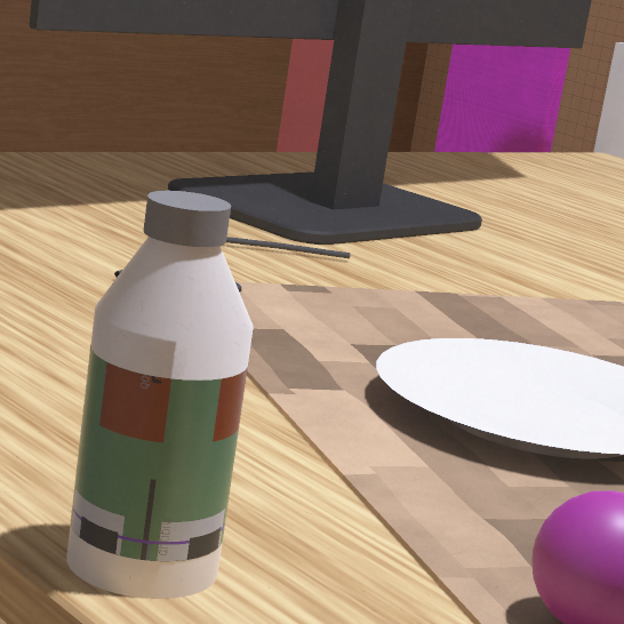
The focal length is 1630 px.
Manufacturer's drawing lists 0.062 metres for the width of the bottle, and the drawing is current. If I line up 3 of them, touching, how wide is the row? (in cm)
18.6 cm
